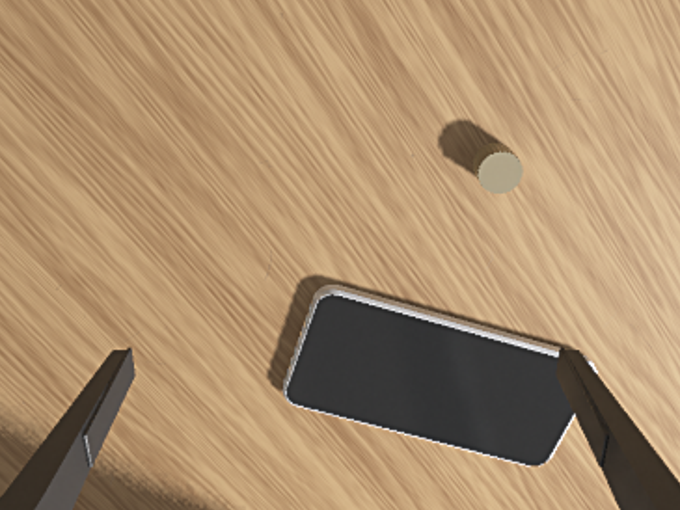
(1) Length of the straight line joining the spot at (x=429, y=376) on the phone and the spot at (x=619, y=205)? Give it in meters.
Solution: 0.129 m.
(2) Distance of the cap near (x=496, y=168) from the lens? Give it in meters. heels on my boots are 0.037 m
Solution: 0.284 m.
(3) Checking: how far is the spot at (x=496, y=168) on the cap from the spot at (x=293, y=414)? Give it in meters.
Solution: 0.178 m.
